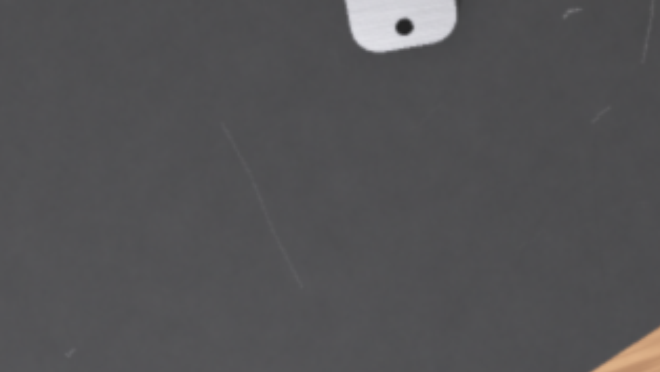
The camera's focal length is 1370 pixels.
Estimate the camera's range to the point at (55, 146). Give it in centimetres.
31 centimetres
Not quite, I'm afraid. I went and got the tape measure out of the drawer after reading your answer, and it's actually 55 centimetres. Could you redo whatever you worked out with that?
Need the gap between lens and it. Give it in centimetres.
55 centimetres
